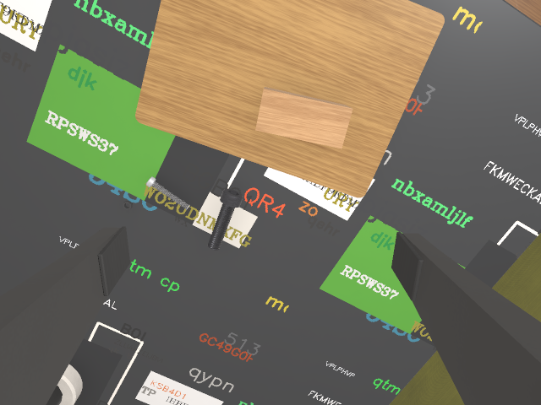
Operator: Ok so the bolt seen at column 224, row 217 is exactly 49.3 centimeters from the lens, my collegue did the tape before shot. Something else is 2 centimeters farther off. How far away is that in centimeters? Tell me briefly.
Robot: That would be 51.3 centimeters.
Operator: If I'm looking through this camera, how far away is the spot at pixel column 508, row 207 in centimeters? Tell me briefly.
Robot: The spot at pixel column 508, row 207 has a depth from the camera of 50.7 centimeters.
